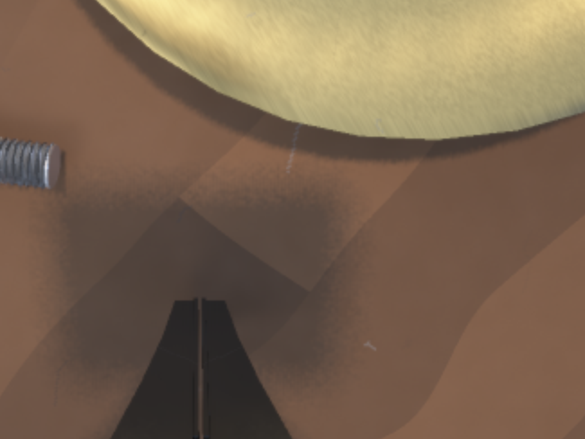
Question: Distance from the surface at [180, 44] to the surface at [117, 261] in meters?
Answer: ~0.058 m.

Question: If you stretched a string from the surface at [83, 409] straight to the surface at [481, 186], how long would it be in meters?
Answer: ~0.112 m.

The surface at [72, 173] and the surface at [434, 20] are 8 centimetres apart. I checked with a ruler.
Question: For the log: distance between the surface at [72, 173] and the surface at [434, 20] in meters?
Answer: 0.08 m.

